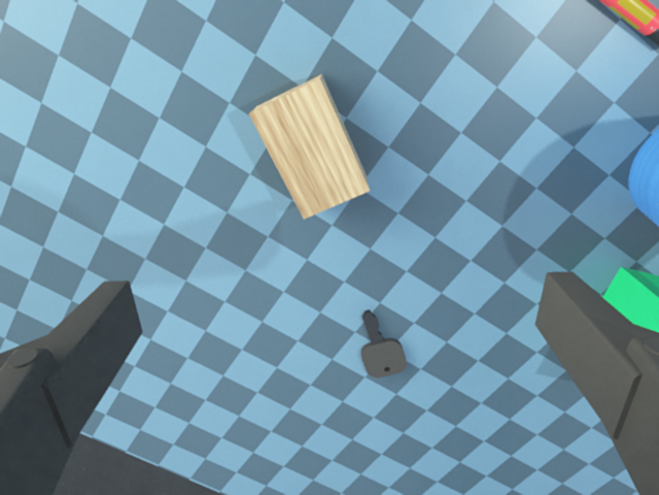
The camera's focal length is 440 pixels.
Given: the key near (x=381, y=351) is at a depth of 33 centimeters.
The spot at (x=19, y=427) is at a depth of 8.1 centimeters.
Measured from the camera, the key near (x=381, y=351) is 33 centimeters away.
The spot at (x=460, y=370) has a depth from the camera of 34.2 centimeters.
